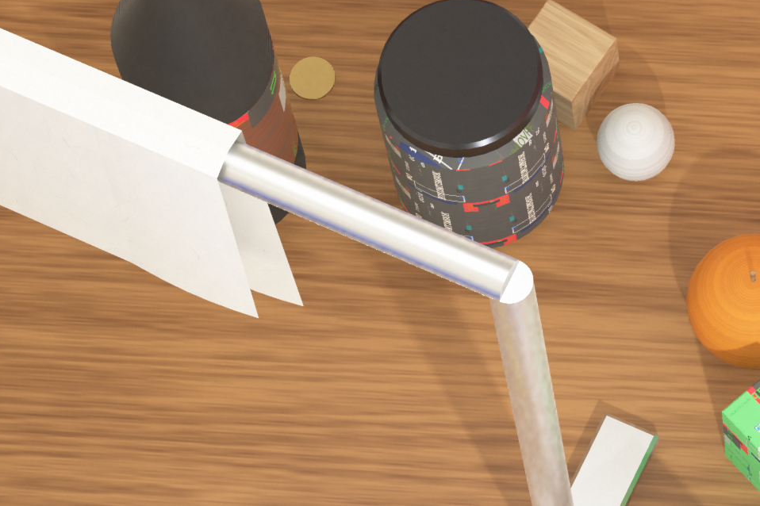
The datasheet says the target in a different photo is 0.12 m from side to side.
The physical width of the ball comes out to 0.04 m.
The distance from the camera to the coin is 2.5 m.
